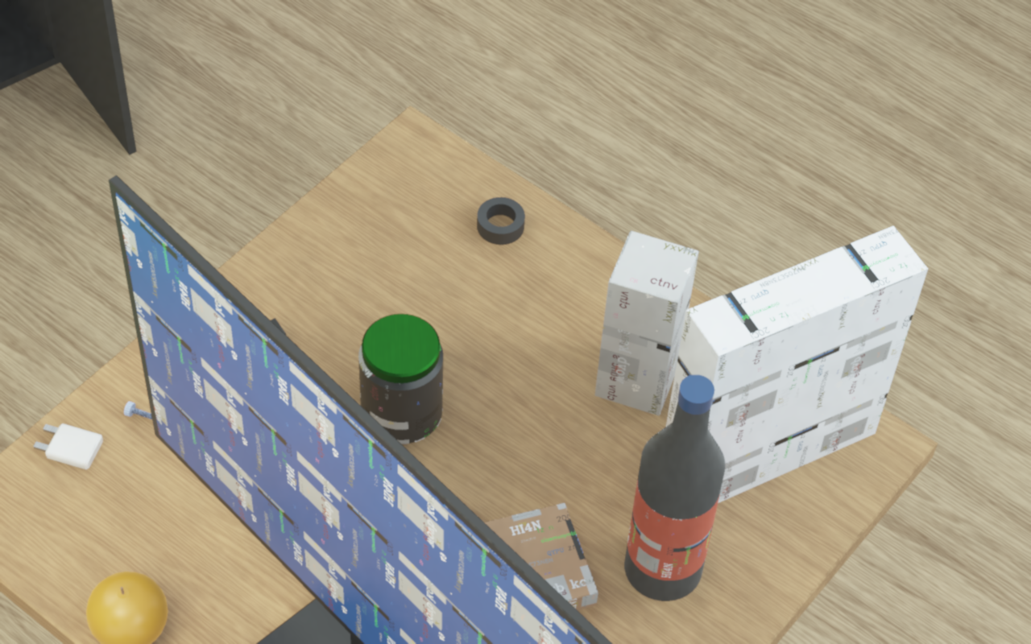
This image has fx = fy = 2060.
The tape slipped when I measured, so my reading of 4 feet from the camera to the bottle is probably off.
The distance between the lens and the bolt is 7 feet.
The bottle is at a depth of 6 feet.
